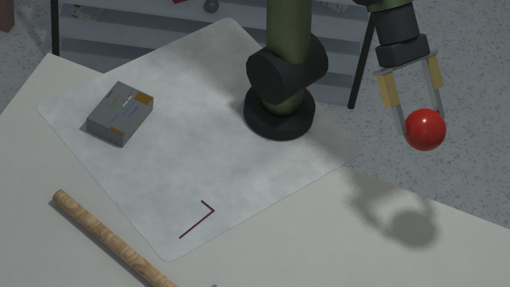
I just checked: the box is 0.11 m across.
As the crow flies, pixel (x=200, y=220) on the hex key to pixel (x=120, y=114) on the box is 0.25 m.
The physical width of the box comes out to 0.11 m.
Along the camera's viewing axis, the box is 2.08 m out.
